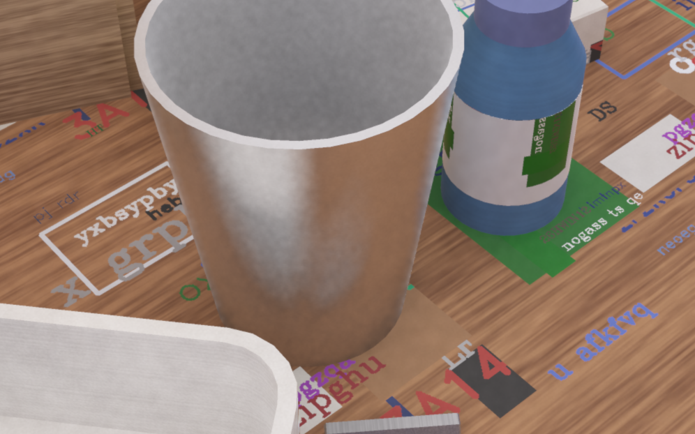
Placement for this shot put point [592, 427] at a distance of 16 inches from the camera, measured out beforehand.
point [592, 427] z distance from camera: 16 inches
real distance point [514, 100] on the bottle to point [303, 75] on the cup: 2.6 inches
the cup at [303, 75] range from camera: 16.7 inches
